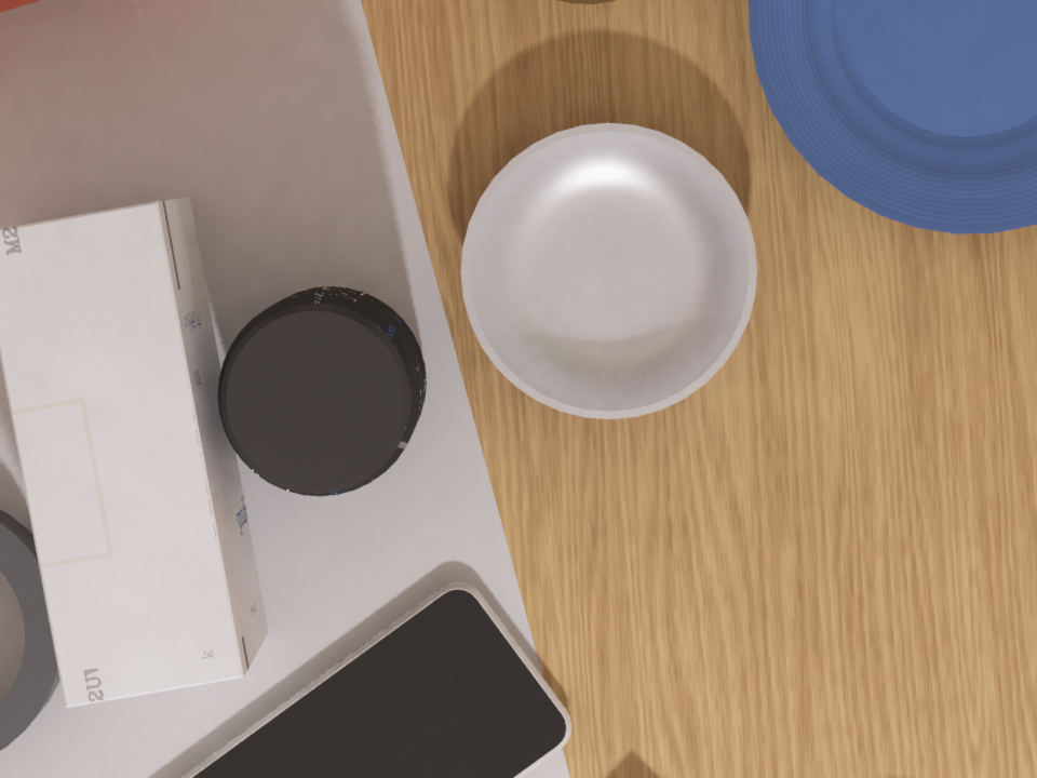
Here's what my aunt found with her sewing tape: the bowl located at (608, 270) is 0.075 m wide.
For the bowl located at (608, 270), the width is 0.075 m.
